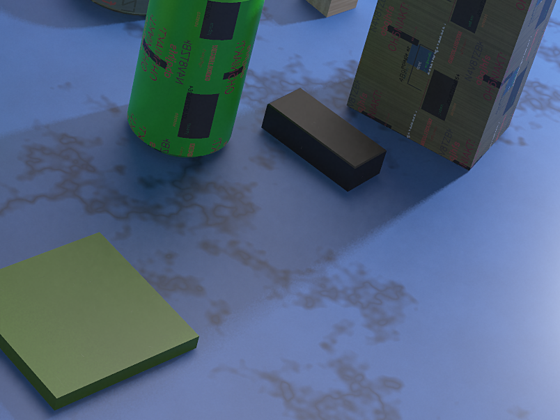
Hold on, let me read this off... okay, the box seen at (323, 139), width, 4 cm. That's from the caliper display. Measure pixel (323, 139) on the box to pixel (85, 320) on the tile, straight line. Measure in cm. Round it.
Around 25 cm

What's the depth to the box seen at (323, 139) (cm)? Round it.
Around 120 cm

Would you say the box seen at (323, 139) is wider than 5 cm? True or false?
False

